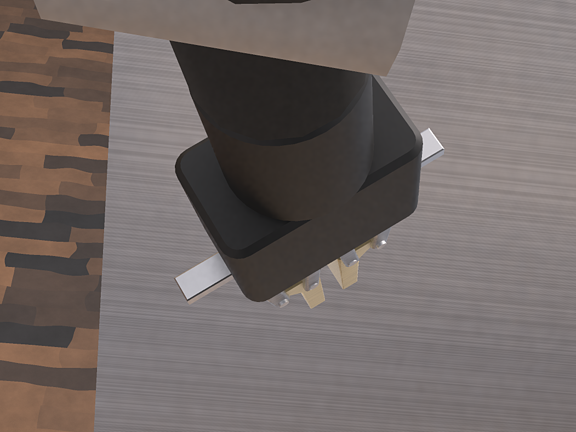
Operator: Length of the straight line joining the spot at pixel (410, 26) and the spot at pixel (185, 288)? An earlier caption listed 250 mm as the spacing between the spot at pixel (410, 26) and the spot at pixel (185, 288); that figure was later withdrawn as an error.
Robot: Roughly 294 mm.
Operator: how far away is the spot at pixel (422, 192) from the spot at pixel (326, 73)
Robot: Roughly 463 mm.
